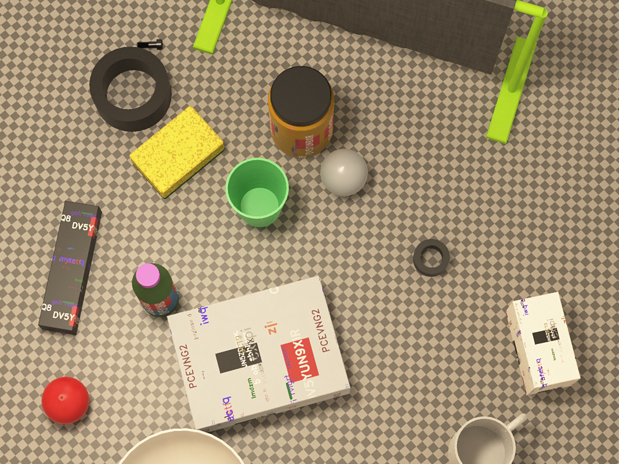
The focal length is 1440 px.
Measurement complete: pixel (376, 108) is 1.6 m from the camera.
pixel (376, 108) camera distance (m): 1.6
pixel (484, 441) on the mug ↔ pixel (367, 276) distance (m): 0.21
